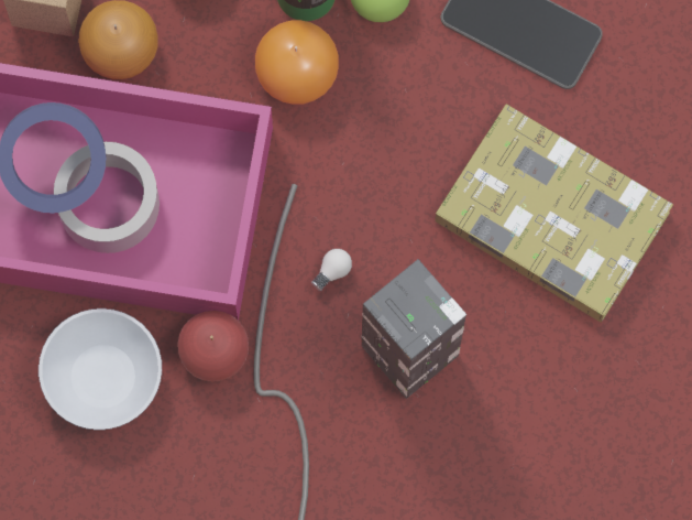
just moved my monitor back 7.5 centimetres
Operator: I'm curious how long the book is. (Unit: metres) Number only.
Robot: 0.19
